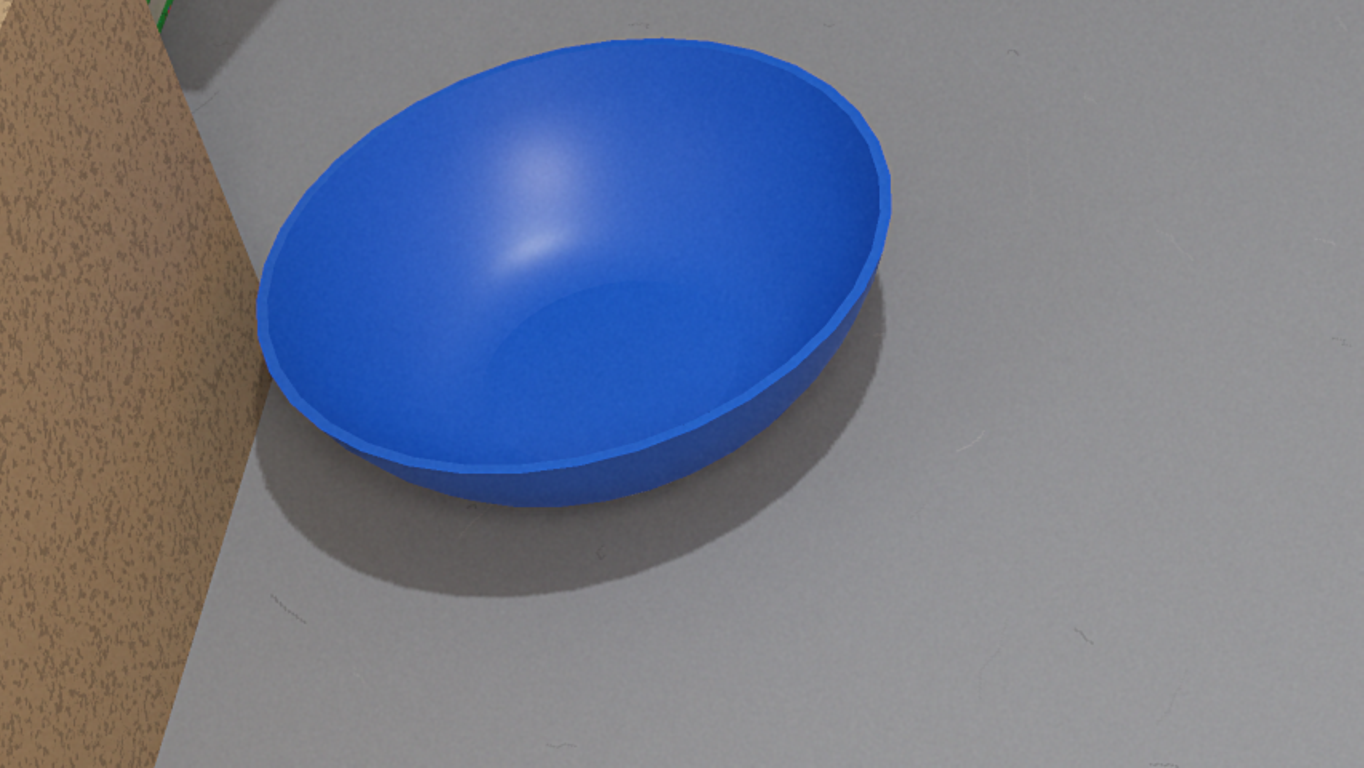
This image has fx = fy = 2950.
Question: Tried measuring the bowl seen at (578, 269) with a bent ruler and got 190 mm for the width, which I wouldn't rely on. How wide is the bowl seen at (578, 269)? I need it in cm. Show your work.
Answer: Distance from the camera ~ 75.1 cm
Edges: (274, 377), (887, 173)
Size in the image = sqrt((887 - 274)**2 + (377 - 173)**2) = 646 px
Physical size = distance from the camera * size in the image / focal length = 75.1 * 646 / 2950 = 16.4 cm
